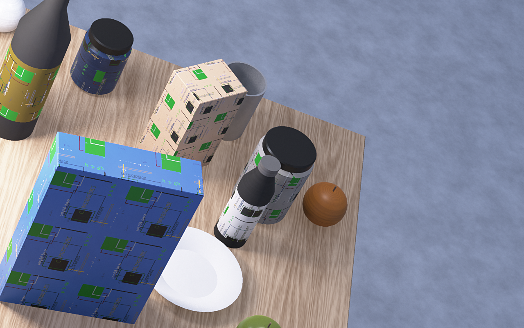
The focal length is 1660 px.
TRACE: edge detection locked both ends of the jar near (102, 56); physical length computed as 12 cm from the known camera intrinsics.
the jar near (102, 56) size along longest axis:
12 cm.
